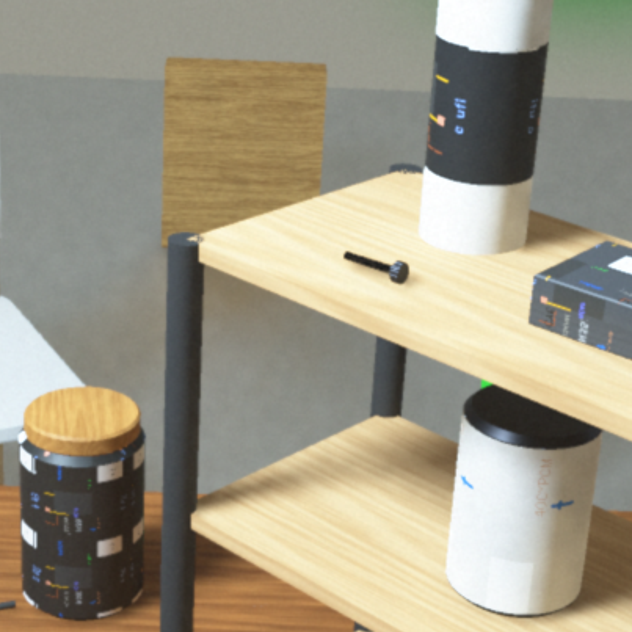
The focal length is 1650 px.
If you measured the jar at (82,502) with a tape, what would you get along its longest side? 16.5 cm.
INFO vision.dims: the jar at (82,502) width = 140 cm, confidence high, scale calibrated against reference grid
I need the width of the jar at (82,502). About 8.6 cm, going by the photo. Is 140 cm a typo?
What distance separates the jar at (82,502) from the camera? 113.9 cm.
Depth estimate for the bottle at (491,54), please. 86 cm.
